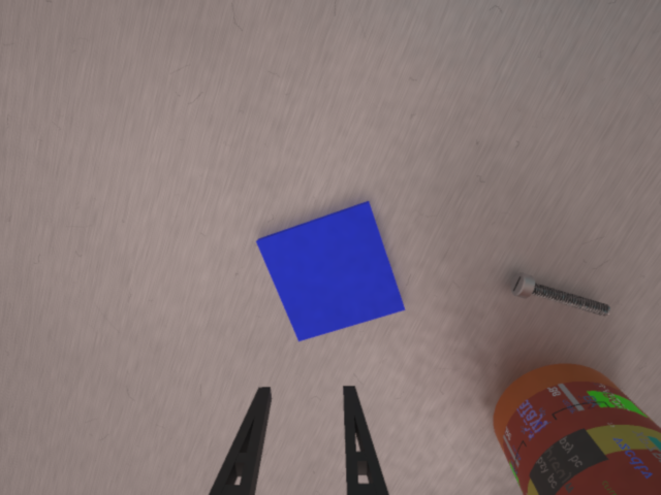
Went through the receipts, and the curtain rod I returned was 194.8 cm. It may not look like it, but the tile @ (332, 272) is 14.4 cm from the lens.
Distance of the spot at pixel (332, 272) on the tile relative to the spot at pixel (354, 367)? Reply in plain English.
It comes to 4.4 cm.
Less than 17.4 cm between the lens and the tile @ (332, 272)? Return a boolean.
true
